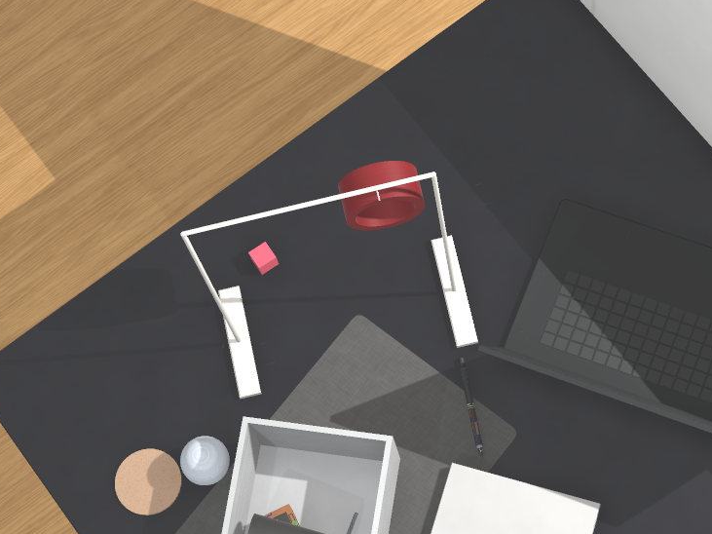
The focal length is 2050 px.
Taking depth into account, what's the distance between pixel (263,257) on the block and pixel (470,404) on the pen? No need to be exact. Around 36 centimeters.
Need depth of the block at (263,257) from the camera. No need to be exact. The camera is 287 centimeters from the block at (263,257).
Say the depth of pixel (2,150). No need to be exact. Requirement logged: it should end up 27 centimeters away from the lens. Approximately 378 centimeters.
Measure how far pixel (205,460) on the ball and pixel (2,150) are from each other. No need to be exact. Roughly 122 centimeters in a straight line.
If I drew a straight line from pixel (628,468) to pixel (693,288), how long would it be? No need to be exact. Estimated: 27 centimeters.
